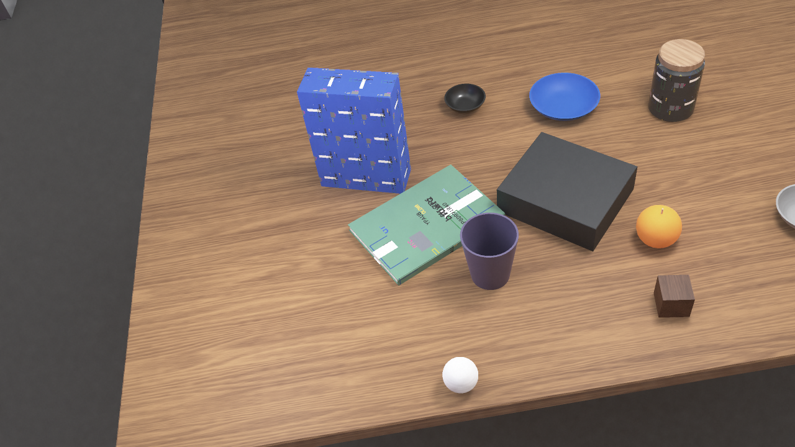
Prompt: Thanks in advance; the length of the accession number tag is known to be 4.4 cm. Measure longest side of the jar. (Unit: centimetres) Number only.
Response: 14

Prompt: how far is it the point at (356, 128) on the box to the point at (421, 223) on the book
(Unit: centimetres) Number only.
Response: 19

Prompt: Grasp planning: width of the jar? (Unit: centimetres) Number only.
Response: 8

